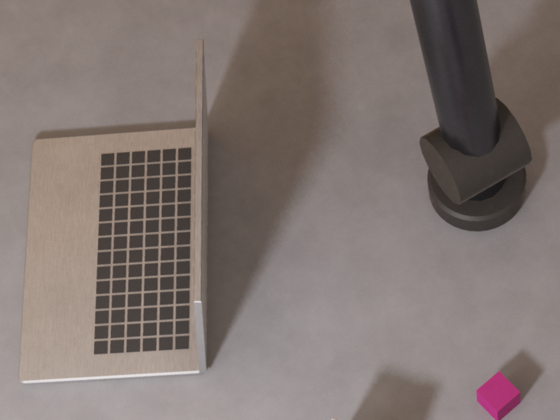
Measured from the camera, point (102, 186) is 210 centimeters away.
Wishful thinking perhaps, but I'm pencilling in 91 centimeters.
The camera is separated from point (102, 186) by 210 centimeters.
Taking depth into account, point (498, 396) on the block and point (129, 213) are 50 centimeters apart.
